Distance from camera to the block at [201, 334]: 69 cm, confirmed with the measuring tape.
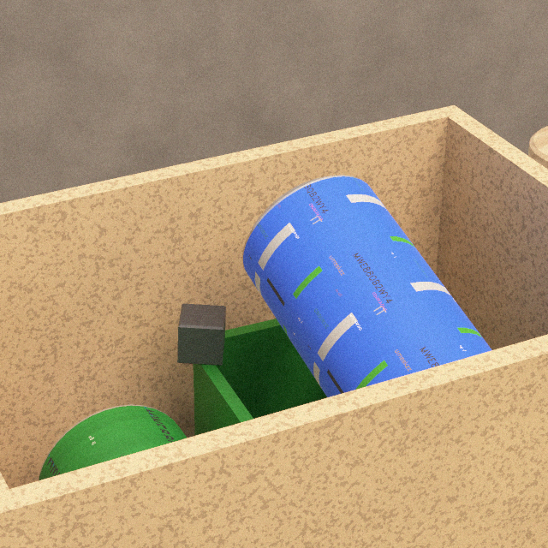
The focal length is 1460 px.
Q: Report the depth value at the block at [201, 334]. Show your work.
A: Distance from the camera: about 69.0 cm, as given
No estimate is needed, so the answer is 69.0 cm.
